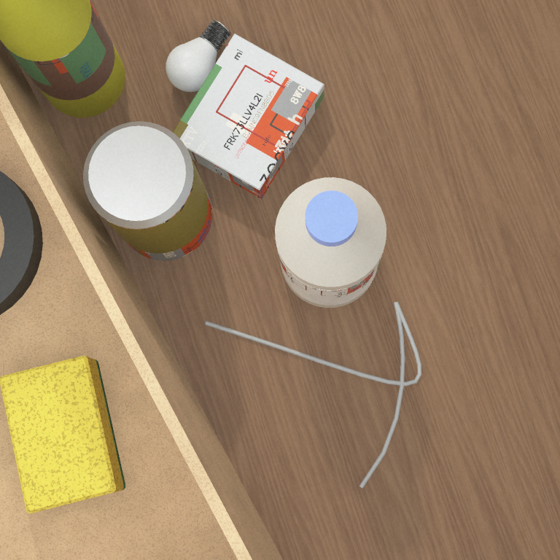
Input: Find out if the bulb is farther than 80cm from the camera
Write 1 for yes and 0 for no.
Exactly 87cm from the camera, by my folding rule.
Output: 1
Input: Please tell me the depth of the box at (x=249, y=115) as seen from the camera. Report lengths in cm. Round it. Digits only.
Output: 87
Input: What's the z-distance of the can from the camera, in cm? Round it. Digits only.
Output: 75
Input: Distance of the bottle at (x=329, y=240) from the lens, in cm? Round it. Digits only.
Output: 71
